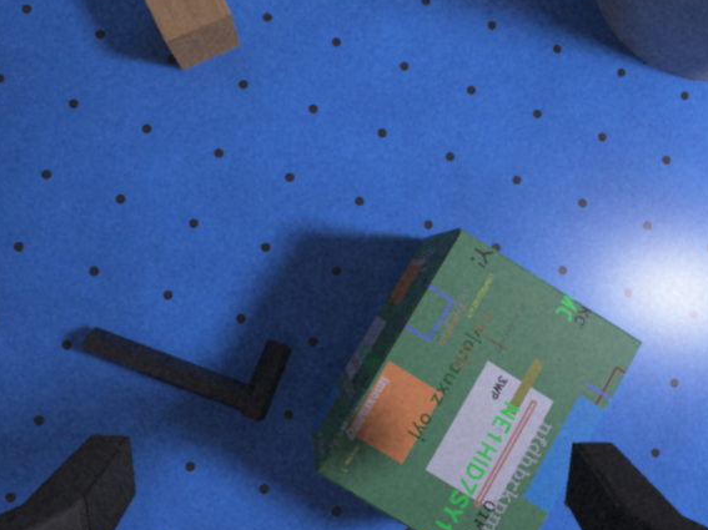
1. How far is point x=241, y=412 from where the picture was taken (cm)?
Roughly 16.5 cm from the viewpoint.
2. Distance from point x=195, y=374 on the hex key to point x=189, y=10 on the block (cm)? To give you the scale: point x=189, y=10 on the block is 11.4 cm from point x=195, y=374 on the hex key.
I get 11.4 cm.
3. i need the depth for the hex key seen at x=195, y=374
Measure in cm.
That's 16.3 cm.
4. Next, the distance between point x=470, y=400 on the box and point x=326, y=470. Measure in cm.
I get 4.1 cm.
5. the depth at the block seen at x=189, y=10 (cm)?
Depth: 15 cm.
